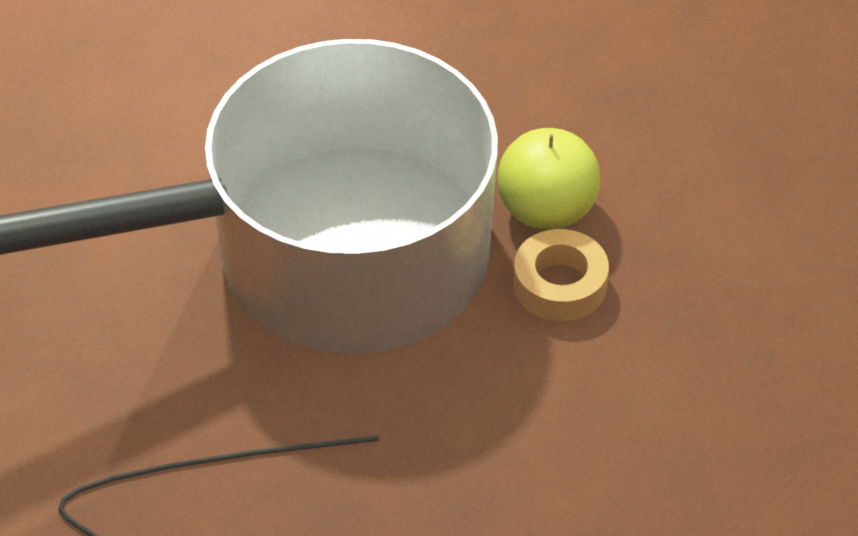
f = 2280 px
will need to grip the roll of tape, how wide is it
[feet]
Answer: 0.2 feet
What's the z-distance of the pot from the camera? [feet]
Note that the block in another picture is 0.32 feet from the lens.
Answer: 4.7 feet
